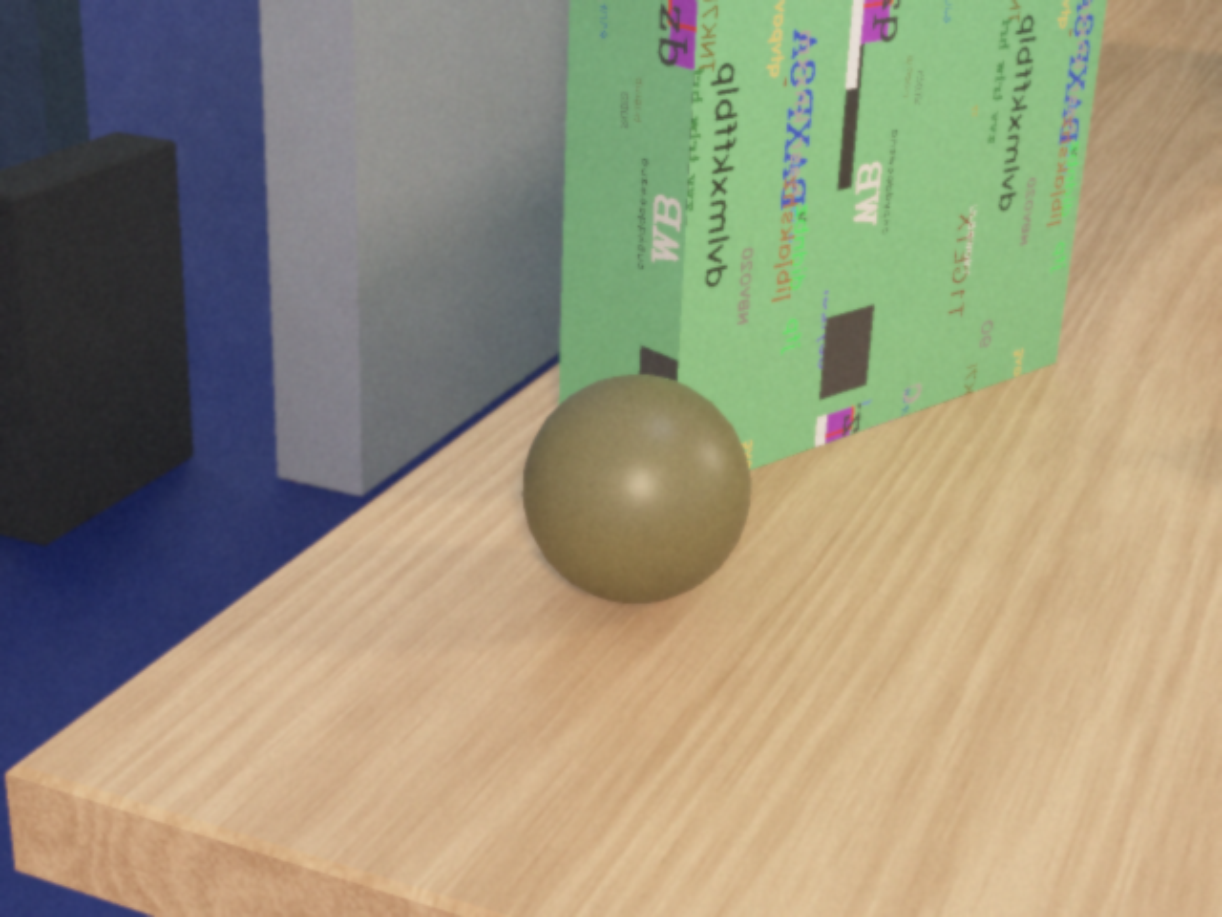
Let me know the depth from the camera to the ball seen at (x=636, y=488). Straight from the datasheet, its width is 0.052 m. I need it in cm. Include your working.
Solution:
Actual size ≈ 5.2 cm (your figure)
Edges: (524, 489), (749, 489)
Size in pixels = 749 - 524 = 225 px
Focal length ≈ 1890 px
Distance = focal length * actual size / size in pixels = 1890 * 5.2 / 225 = 43.7 cm
